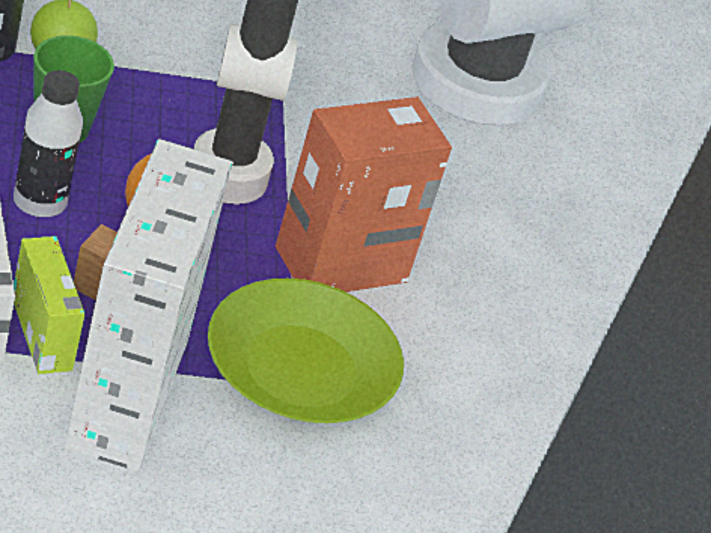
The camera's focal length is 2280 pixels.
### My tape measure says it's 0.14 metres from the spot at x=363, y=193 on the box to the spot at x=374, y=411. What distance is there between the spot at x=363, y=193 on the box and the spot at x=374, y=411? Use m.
0.14 m.

